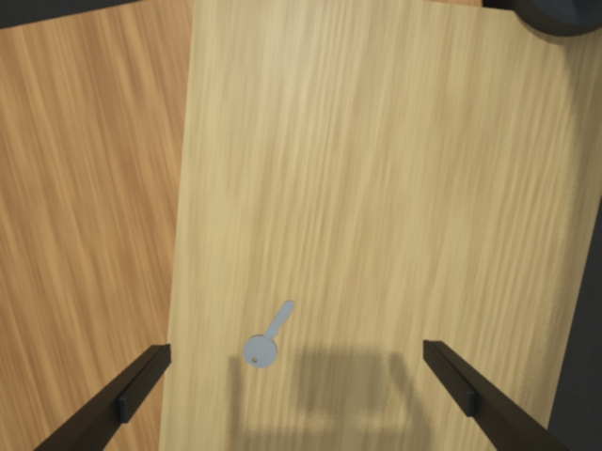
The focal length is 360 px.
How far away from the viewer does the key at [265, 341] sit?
263 millimetres
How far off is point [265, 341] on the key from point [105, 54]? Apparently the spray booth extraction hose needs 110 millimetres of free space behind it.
228 millimetres
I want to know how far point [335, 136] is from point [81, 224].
191 millimetres
